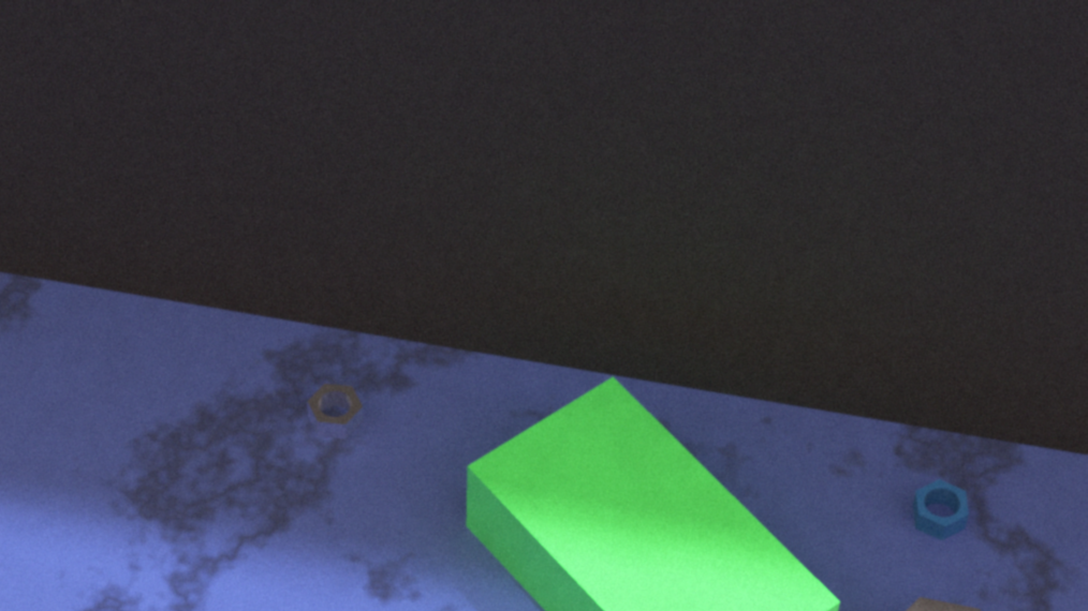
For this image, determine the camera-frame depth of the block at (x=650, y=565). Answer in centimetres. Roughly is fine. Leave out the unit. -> 55
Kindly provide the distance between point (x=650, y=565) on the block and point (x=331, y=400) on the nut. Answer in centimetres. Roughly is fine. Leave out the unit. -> 8
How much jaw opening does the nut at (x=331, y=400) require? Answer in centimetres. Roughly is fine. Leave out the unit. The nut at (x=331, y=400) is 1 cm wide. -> 1
